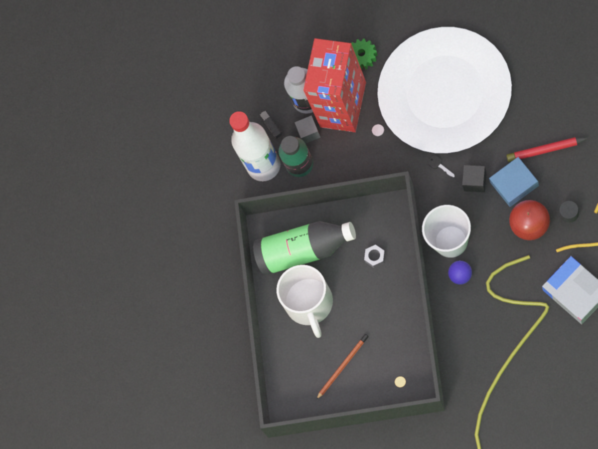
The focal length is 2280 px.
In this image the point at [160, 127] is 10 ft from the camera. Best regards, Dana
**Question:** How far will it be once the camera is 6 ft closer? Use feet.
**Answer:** 4 ft.

